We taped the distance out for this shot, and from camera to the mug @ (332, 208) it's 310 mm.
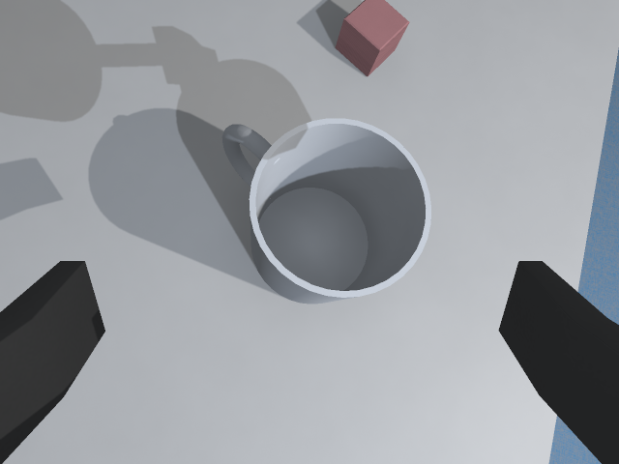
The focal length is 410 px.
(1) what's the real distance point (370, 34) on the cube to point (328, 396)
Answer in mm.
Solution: 268 mm
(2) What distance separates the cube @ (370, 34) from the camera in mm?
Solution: 307 mm
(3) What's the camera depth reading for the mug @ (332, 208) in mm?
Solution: 310 mm
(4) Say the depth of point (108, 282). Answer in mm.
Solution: 282 mm
